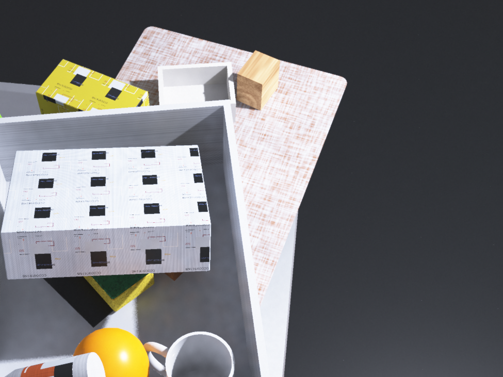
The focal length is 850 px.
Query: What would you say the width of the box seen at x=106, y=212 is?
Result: 20.8 cm
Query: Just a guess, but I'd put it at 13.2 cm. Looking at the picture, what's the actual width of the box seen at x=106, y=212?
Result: 20.8 cm
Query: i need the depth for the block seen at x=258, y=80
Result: 113.4 cm
